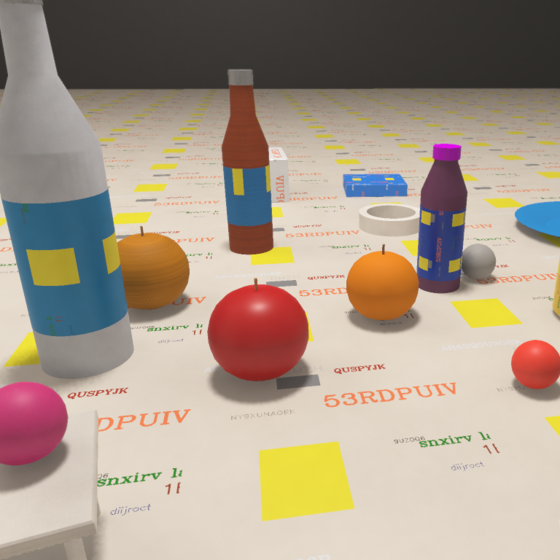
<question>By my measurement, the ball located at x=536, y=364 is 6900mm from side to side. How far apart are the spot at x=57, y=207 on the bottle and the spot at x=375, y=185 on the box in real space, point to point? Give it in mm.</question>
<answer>about 687mm</answer>
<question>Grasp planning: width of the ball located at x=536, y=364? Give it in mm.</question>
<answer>6900mm can't be right. It looks like about 39mm.</answer>
